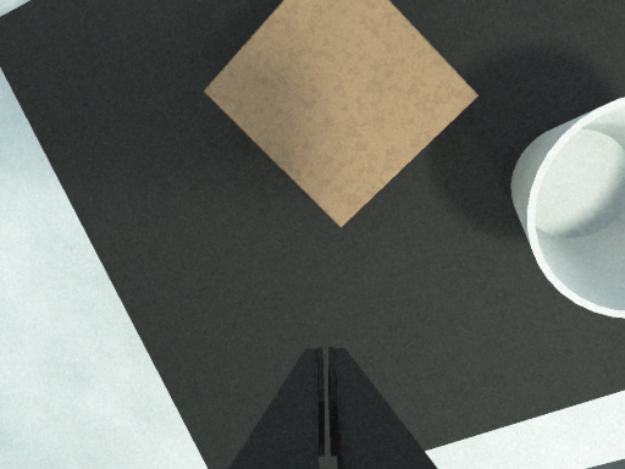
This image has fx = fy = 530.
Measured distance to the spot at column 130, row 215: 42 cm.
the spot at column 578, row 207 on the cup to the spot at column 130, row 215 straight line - 34 cm
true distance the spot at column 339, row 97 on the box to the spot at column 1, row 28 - 27 cm
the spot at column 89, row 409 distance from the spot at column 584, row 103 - 47 cm
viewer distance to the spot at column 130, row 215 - 42 cm
